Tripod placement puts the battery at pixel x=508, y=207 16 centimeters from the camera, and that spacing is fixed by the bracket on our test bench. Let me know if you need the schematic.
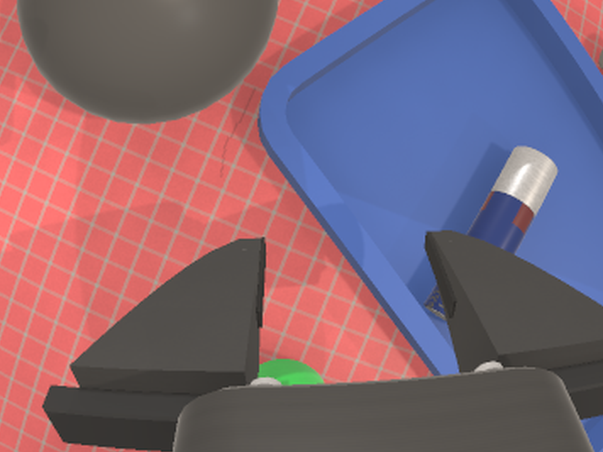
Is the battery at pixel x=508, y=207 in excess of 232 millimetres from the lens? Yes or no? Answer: no
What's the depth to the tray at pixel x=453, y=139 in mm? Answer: approx. 175 millimetres
